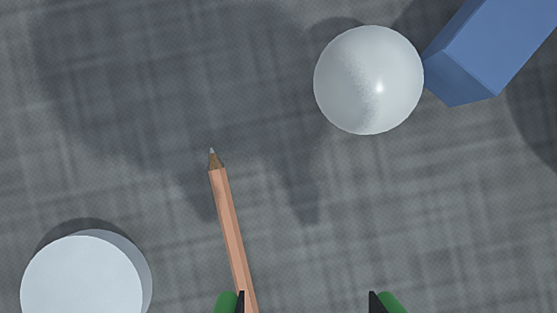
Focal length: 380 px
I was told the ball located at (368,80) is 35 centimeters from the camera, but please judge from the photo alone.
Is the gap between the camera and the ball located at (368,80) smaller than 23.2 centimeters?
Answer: yes
